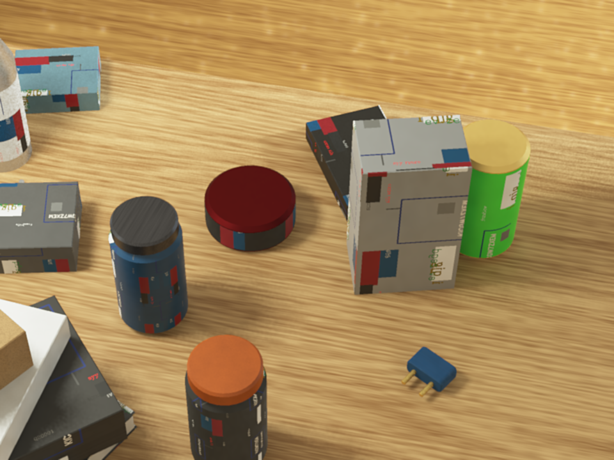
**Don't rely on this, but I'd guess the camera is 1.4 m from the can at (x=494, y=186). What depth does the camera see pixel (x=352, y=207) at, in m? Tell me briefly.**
Along the camera's viewing axis, pixel (x=352, y=207) is 1.204 m out.

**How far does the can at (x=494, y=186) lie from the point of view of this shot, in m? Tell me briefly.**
The can at (x=494, y=186) sits 1.189 m from the camera.

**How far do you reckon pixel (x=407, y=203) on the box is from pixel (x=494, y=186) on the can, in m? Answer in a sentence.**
The vector from pixel (x=407, y=203) on the box to pixel (x=494, y=186) on the can has a length of 0.089 m.

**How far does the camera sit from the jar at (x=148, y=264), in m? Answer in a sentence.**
Measured from the camera, the jar at (x=148, y=264) is 1.126 m away.

